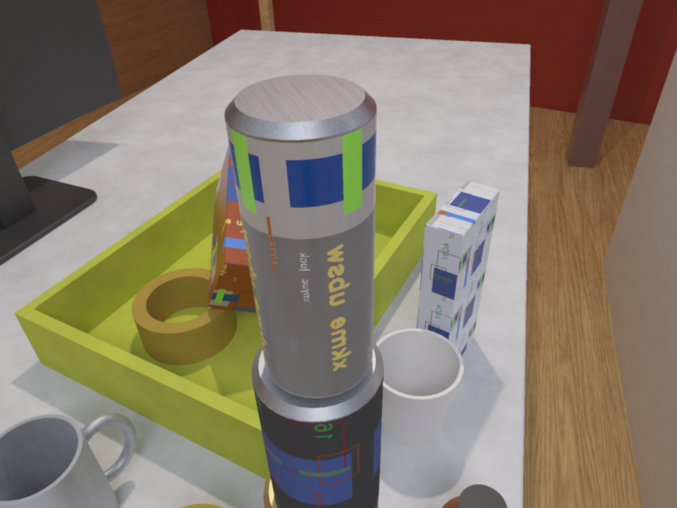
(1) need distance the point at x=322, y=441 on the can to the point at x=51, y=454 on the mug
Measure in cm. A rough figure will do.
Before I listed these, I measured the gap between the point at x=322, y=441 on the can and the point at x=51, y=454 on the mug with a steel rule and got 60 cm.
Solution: 60 cm.
